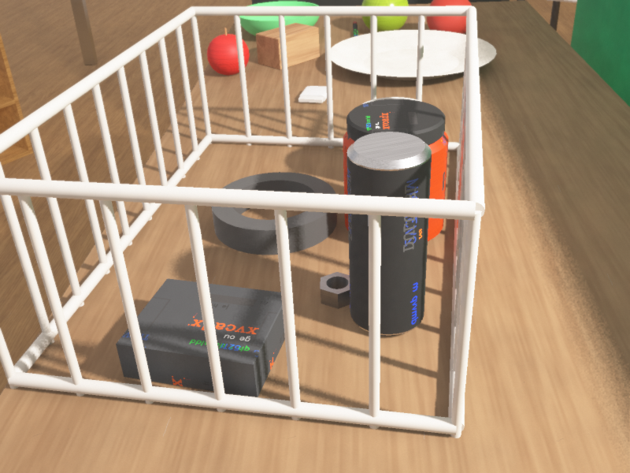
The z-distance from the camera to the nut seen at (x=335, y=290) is 51 centimeters.
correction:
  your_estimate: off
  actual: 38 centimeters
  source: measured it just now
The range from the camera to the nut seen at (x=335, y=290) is 38 centimeters.
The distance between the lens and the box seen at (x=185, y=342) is 33 centimeters.
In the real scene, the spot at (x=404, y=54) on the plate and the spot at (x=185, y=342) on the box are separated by 56 centimeters, point to point.
